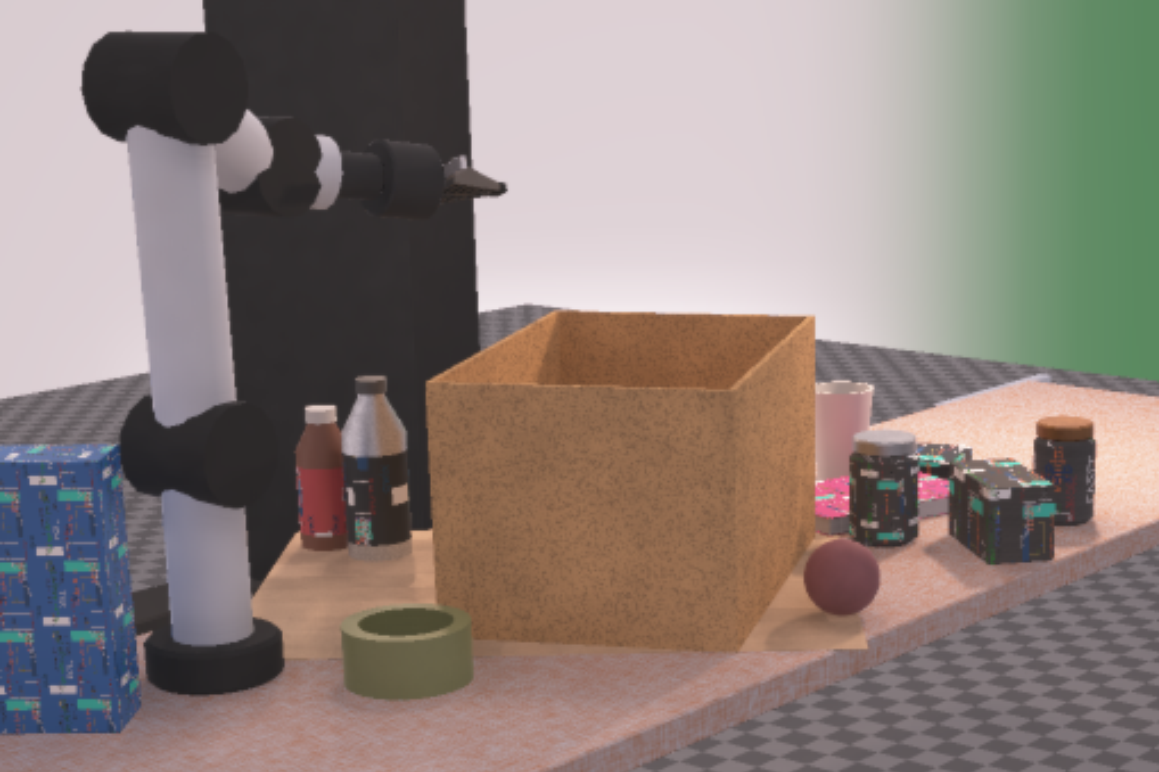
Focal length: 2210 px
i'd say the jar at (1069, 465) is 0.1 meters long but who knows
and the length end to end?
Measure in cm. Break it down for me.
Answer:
Depth ~ 219.2 cm
Edge pixels: (1064, 417), (1064, 524)
Size in the image = 524 - 417 = 107 px
Physical size = depth * size in the image / focal length = 219.2 * 107 / 2210 = 10.6 cm
